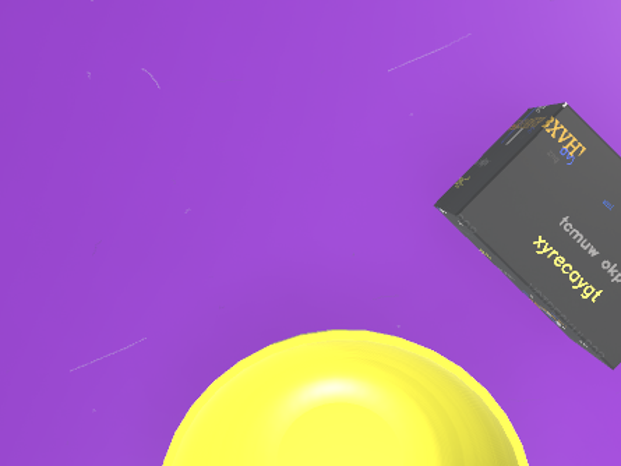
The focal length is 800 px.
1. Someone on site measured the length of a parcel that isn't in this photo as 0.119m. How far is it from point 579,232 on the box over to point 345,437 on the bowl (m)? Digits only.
0.12
